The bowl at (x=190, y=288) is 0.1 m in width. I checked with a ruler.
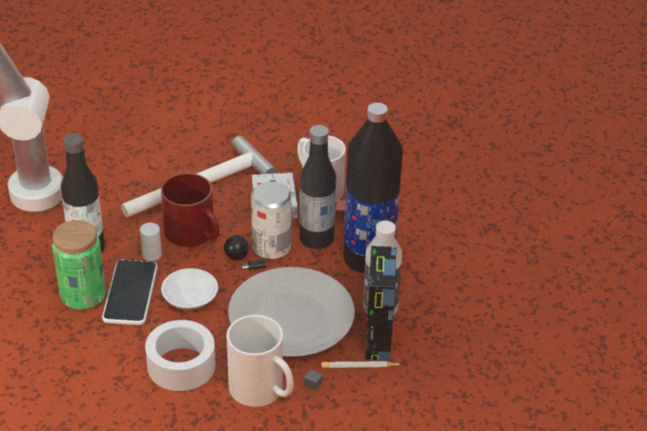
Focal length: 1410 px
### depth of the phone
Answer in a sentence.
That's 2.56 m.

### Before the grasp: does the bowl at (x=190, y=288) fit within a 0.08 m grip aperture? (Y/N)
N

